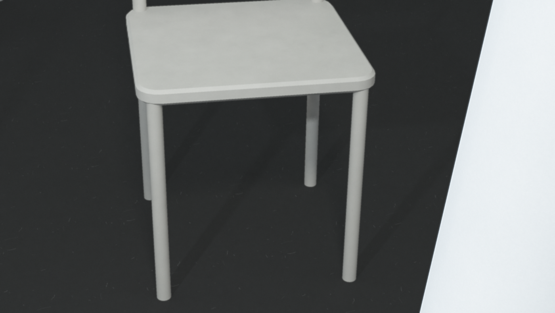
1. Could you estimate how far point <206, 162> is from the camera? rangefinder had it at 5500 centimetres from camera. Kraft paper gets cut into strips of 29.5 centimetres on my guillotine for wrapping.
Roughly 243.3 centimetres. The 5500 centimetres figure must have the wrong number or unit.
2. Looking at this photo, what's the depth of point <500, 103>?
21.3 centimetres
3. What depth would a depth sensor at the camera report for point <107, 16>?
326.6 centimetres
